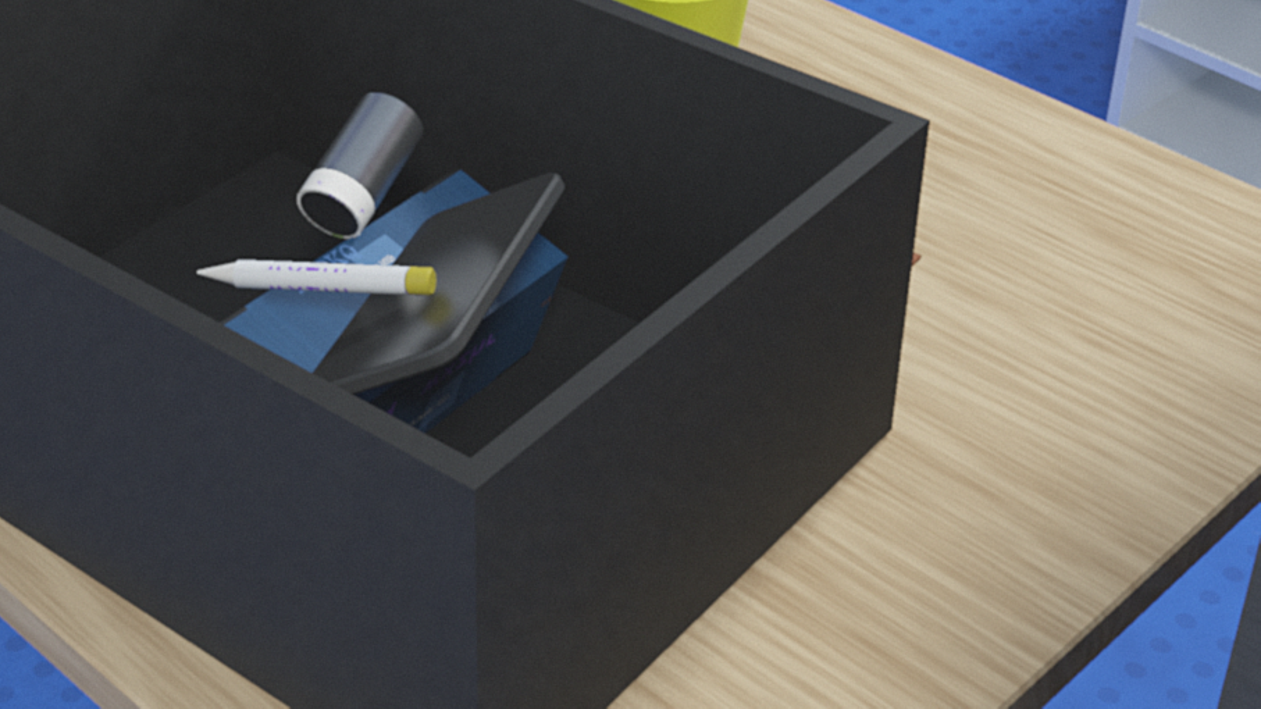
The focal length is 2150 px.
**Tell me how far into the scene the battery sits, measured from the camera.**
The battery has a depth from the camera of 96.1cm.

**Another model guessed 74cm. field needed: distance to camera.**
In camera coordinates, the battery has a depth of 96.1cm.

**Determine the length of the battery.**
The overall length of the battery works out to 6.8cm.

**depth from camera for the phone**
The distance between the lens and the phone is 86.3cm.

